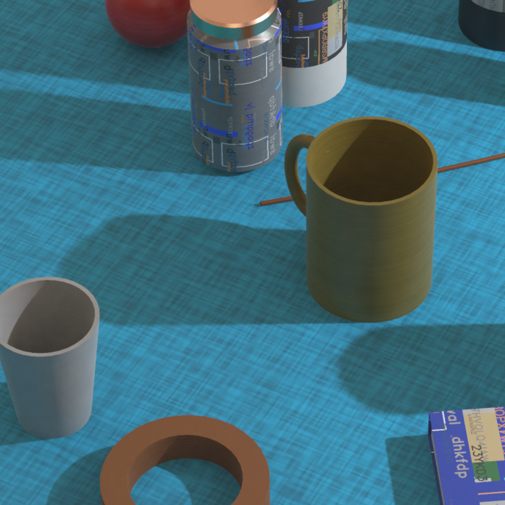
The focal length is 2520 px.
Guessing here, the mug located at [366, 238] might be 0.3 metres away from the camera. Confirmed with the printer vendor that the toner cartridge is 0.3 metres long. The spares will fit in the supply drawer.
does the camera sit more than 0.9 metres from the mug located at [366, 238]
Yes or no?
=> Yes.
